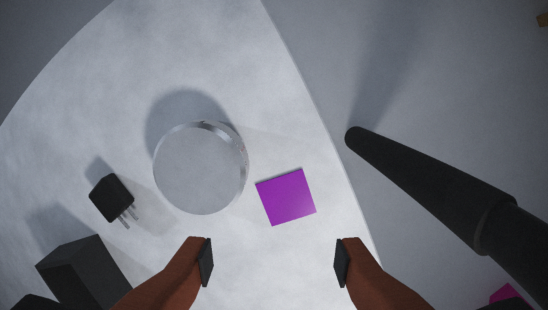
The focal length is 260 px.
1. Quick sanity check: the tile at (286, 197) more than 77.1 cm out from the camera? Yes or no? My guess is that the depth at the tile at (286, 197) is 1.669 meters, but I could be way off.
no
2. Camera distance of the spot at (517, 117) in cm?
87.5
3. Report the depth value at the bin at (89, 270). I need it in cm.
22.7
